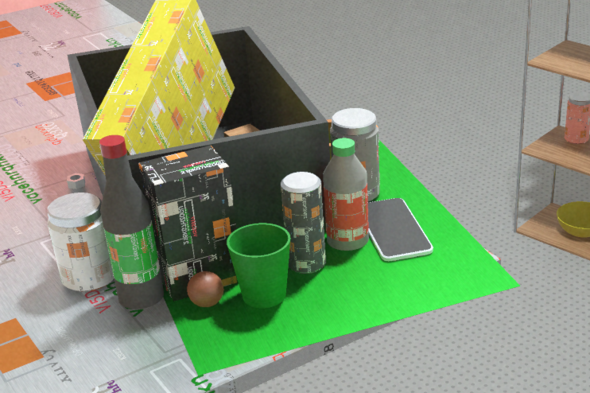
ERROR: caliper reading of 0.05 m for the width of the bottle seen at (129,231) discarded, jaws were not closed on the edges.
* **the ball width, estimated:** 0.05 m
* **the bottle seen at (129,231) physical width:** 0.06 m
